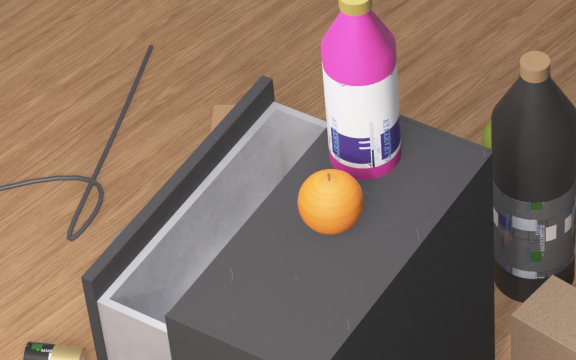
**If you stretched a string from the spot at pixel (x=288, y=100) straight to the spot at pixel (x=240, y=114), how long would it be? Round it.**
About 49 centimeters

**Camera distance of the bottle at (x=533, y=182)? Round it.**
About 239 centimeters

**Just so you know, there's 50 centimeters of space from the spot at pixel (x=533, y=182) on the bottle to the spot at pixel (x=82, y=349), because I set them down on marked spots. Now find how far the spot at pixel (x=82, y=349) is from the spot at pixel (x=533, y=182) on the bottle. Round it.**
50 centimeters

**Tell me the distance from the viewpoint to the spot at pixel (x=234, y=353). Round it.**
About 205 centimeters

